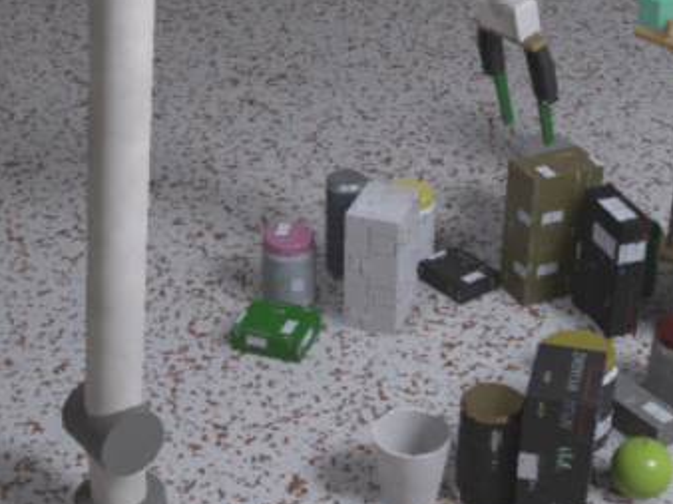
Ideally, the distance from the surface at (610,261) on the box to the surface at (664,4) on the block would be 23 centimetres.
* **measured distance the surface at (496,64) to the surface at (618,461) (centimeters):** 45
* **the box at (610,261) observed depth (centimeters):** 169
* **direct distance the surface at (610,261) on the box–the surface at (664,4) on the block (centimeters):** 33
